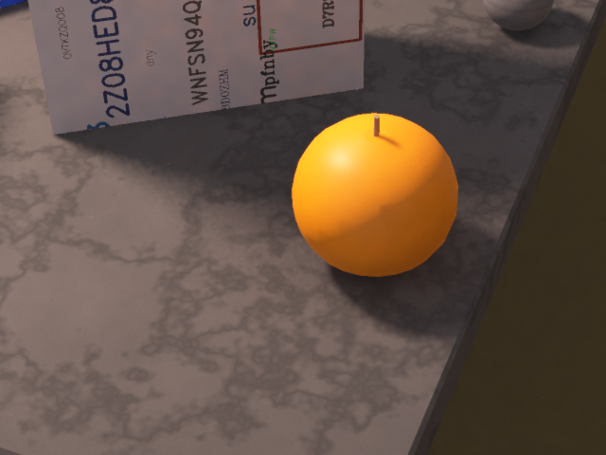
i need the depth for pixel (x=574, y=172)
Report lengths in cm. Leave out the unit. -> 174.8
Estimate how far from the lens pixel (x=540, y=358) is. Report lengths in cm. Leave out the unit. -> 150.5
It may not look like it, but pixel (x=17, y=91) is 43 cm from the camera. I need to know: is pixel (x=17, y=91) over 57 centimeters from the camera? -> no
